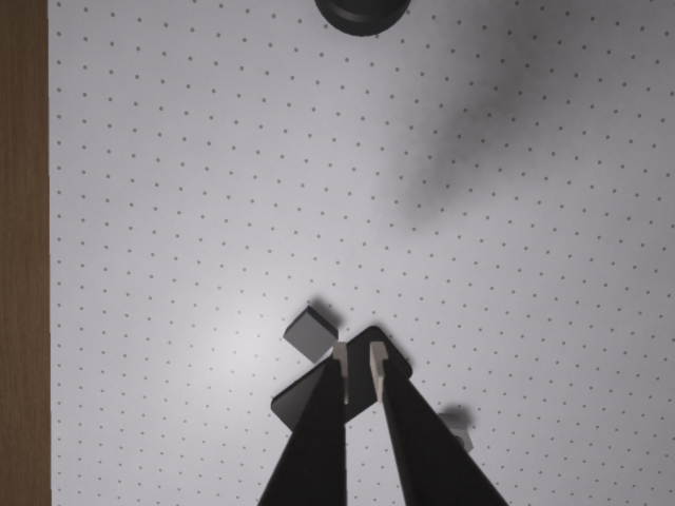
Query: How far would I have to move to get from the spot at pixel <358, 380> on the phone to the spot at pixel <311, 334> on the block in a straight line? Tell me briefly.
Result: I get 2.9 inches.
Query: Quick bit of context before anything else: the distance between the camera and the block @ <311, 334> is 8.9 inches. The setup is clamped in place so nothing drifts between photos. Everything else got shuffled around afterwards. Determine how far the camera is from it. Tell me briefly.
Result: It's 8.9 inches.
